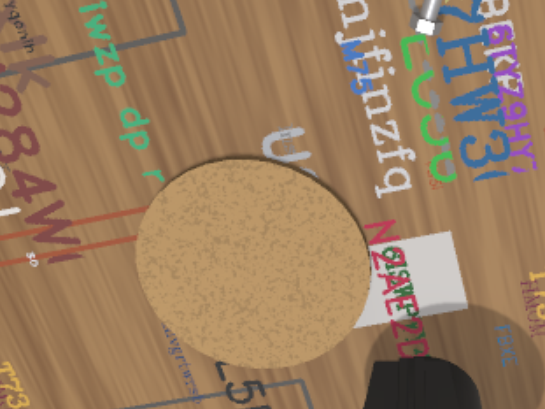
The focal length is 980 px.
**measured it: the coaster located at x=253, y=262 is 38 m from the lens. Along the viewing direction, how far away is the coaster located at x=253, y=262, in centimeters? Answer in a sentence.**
I think there's been a mix-up: it looks like 37.9 centimetres, not 38 m.

